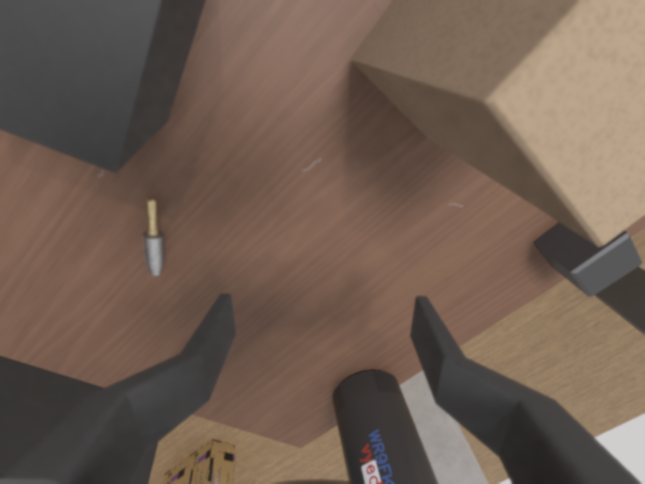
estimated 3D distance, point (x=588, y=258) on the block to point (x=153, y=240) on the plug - 21.4 centimetres
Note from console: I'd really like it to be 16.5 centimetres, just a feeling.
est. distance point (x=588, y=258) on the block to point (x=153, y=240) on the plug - 21.4 centimetres
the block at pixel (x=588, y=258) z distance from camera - 16.4 centimetres
